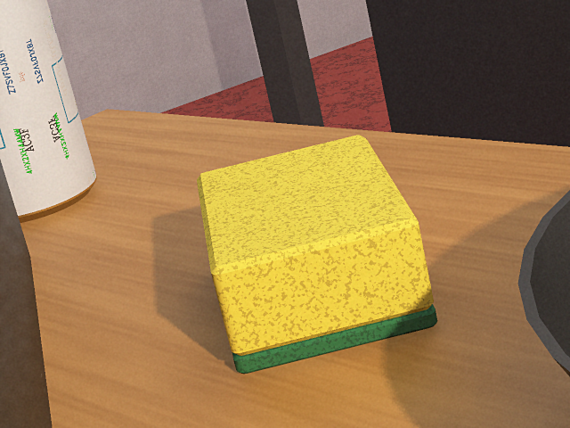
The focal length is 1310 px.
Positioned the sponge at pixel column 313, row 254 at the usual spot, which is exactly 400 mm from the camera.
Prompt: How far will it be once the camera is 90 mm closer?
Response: 310 mm

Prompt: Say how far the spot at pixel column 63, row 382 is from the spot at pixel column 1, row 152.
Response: 184 mm

